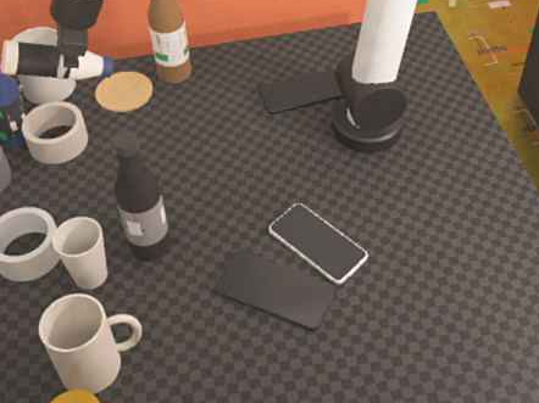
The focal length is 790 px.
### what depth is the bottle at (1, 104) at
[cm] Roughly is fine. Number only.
124

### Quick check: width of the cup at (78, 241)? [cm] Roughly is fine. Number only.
6

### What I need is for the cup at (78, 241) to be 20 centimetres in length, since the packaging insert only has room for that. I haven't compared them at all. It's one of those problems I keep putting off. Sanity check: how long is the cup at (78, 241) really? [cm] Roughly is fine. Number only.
10

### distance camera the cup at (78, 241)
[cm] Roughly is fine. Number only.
111

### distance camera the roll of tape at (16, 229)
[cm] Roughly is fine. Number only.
116

